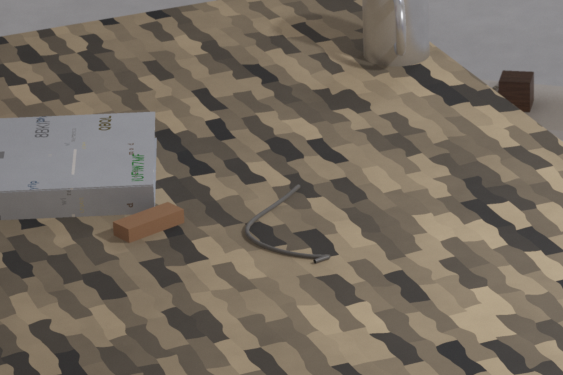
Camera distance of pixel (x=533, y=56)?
Roughly 16.2 ft.
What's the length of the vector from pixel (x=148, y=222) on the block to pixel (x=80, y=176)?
Roughly 0.3 ft.
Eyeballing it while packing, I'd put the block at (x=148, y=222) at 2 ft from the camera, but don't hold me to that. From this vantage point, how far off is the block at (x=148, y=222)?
Roughly 7.9 ft.
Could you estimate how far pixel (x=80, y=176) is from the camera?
Roughly 8.1 ft.
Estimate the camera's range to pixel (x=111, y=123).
Roughly 8.5 ft.
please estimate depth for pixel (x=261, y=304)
Roughly 7.5 ft.
